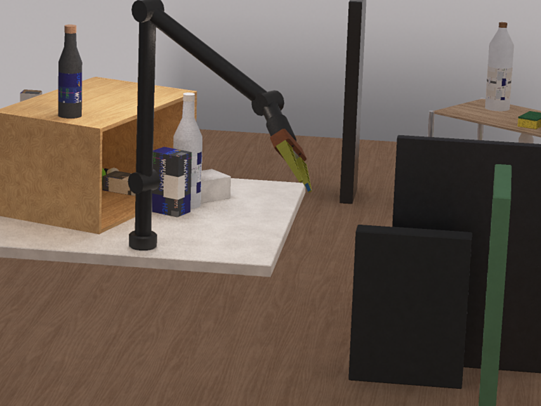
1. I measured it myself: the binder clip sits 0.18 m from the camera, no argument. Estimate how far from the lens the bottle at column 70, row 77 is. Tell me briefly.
The bottle at column 70, row 77 has a depth from the camera of 4.77 m.
